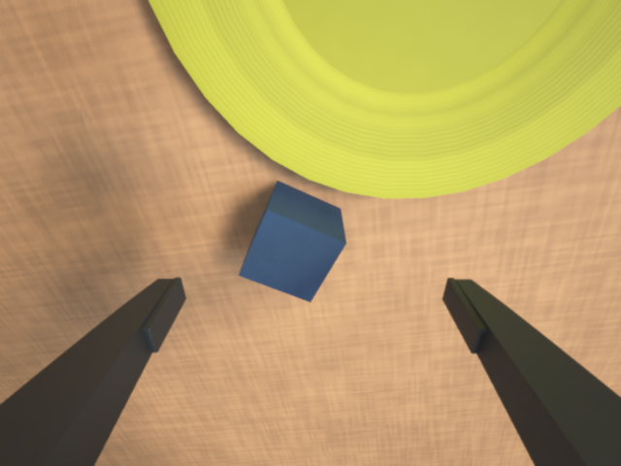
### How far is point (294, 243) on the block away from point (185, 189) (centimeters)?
7 cm

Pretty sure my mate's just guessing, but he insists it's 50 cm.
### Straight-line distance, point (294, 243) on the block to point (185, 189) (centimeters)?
7 cm

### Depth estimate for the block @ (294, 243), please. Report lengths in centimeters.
14 cm

